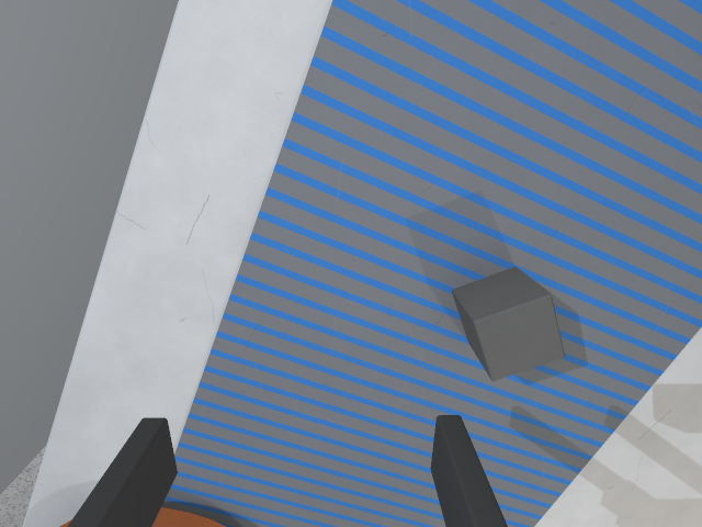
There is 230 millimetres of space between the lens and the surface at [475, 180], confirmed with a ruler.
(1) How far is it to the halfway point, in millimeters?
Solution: 115 millimetres
